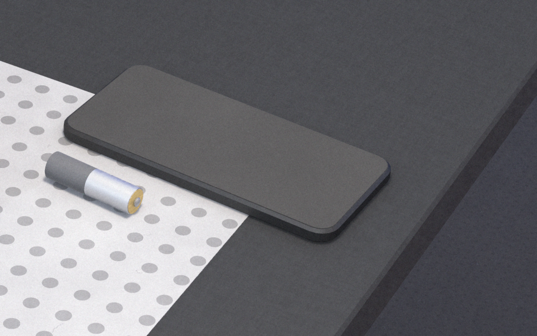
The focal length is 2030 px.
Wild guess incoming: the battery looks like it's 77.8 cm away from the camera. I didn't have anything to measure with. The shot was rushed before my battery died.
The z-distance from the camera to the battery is 99.6 cm.
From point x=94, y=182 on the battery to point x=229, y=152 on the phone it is 7.7 cm.
